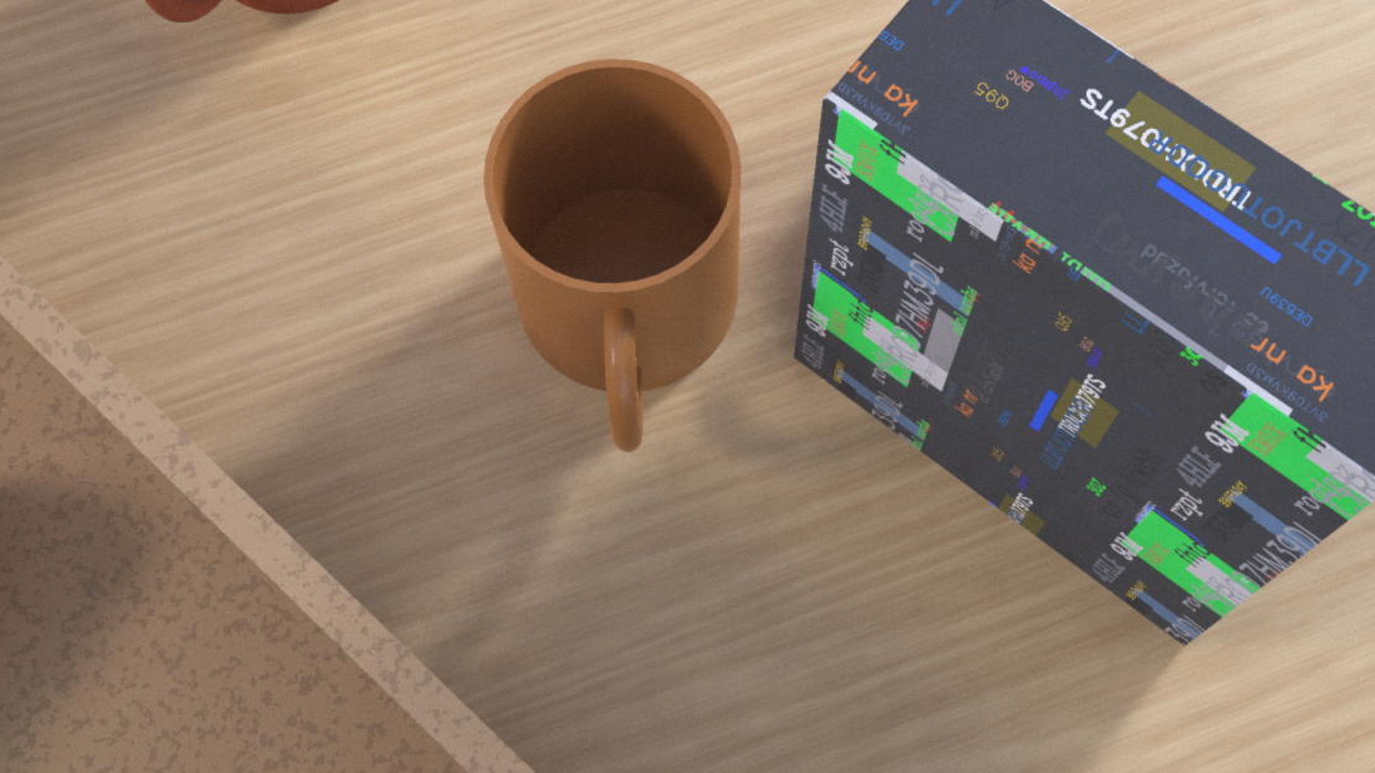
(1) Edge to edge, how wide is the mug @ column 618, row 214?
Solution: About 0.081m across.
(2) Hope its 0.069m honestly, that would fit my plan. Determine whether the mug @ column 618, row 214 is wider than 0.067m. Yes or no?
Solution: yes
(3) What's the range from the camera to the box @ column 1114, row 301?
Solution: Roughly 0.455m from the viewpoint.
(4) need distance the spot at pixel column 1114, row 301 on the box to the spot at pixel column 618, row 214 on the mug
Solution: Around 0.271m.
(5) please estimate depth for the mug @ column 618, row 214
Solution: 0.687m.
